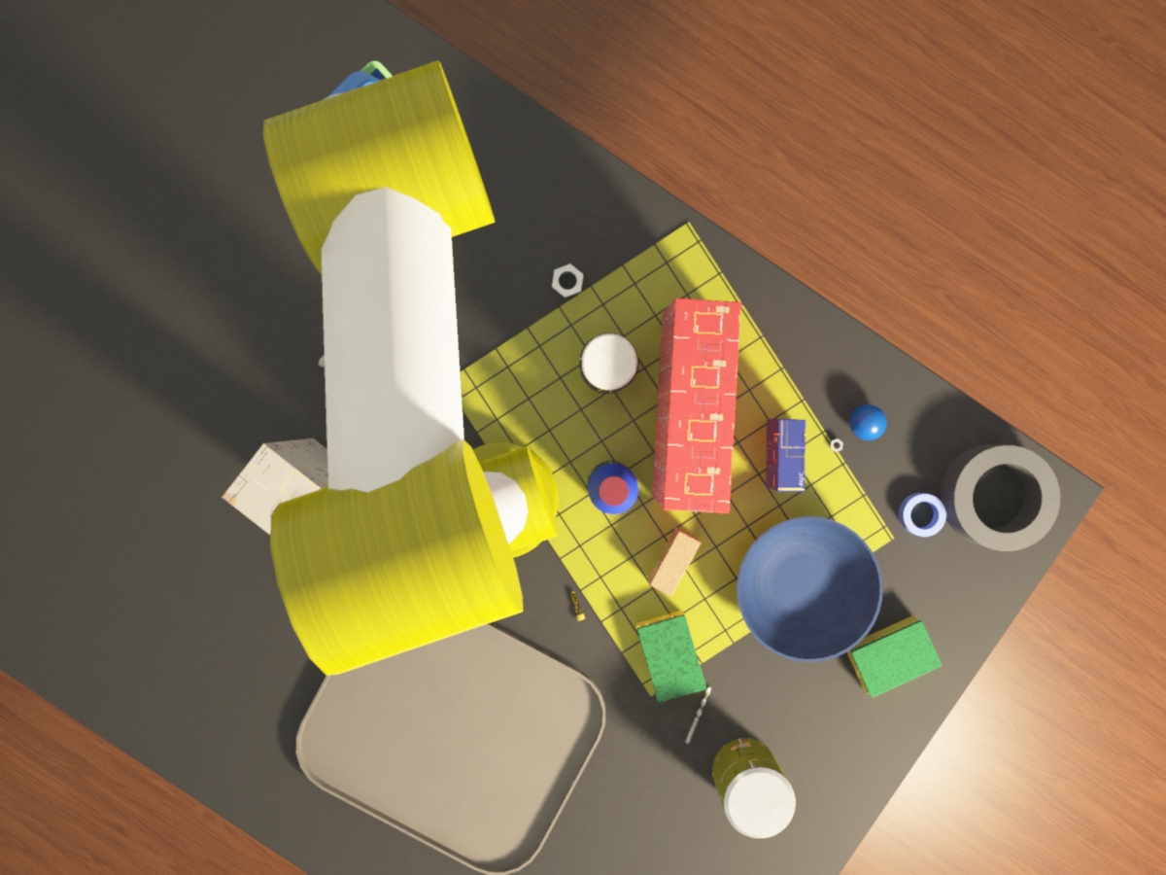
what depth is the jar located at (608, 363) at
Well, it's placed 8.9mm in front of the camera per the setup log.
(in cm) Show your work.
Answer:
8.9mm can't be right, so I'll go by the picture.
Actual span ≈ 5.9 cm
Edges: (579, 363), (637, 363)
Span in pixels = 637 − 579 = 58 px
Focal length ≈ 1080 px
Distance = focal length × actual span ÷ span in pixels = 1080 × 5.9 ÷ 58 = 109.9 cm
